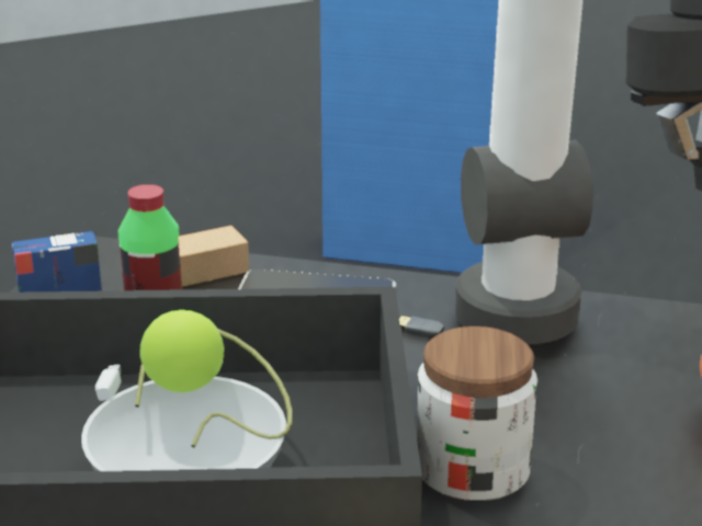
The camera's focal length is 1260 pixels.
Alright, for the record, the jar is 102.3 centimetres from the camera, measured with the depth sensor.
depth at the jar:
102.3 centimetres.
